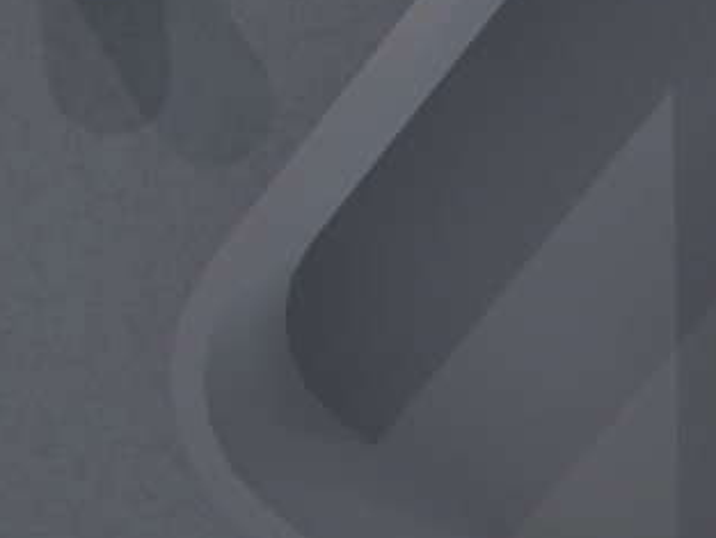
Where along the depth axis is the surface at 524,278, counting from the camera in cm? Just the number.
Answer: 25.4
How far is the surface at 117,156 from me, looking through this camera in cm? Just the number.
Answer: 26.4
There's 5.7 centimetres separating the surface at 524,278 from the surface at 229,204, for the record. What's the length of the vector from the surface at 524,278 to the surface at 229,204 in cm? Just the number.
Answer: 5.7
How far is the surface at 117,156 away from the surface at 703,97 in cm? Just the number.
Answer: 10.9
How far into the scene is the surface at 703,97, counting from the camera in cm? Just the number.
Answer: 24.5
